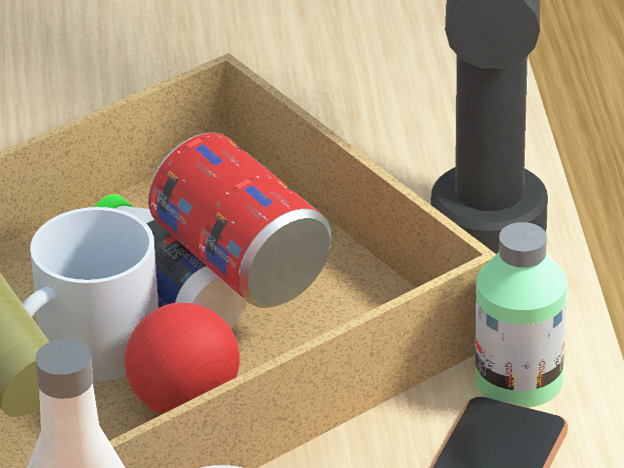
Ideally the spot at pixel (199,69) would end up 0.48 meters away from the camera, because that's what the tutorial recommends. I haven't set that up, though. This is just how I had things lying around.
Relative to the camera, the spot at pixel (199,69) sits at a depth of 2.05 meters.
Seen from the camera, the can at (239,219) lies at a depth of 1.85 meters.
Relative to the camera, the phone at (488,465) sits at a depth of 1.81 meters.
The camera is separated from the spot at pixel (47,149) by 1.99 meters.
